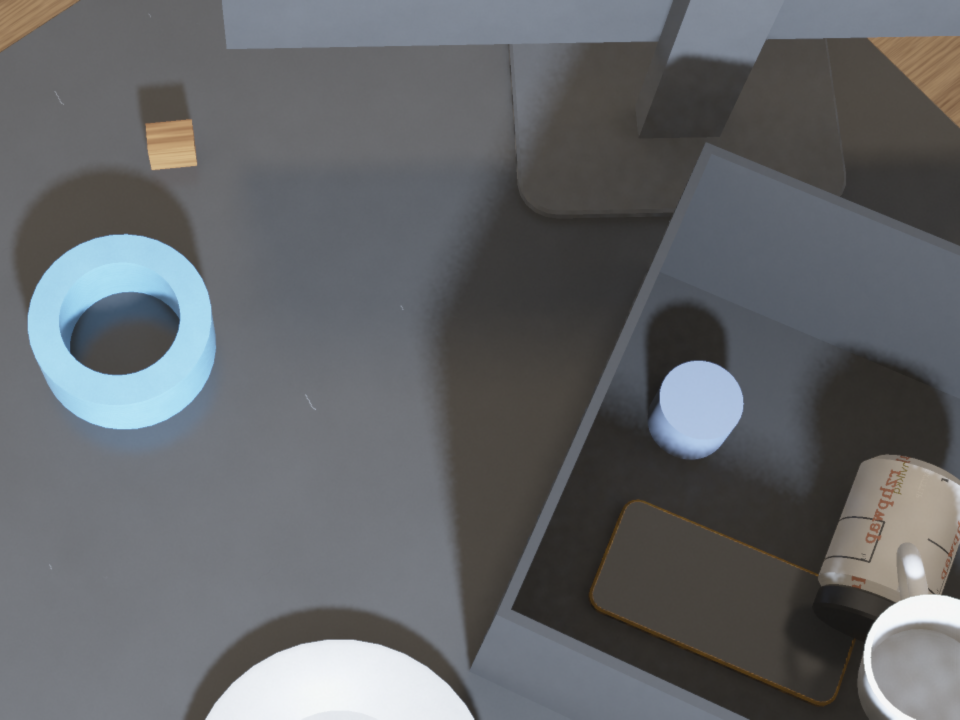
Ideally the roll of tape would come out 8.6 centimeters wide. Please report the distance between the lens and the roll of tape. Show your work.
Actual span ≈ 11.3 cm
Edges: (39, 365), (208, 297)
Span in the image = √((208 − 39)² + (365 − 297)²) = 182 px
Focal length ≈ 1680 px
Depth = focal length × actual span ÷ span in the image = 1680 × 11.3 ÷ 182 = 104.3 cm
